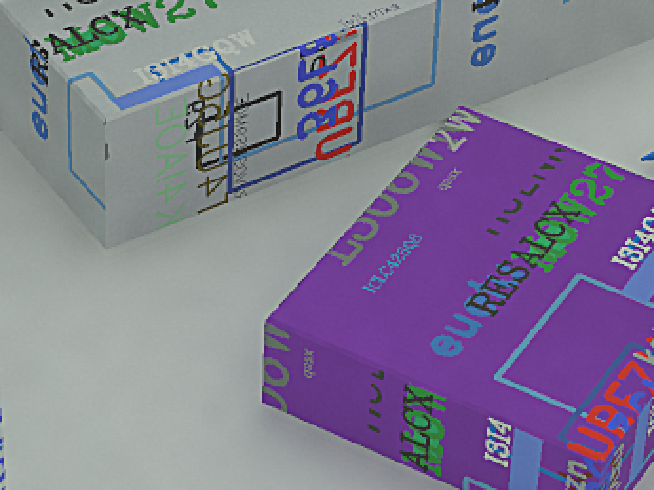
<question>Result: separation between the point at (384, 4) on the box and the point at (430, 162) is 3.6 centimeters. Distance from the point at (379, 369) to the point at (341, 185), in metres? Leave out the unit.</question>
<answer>0.076</answer>
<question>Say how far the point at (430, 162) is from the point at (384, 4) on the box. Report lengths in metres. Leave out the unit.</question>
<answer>0.036</answer>
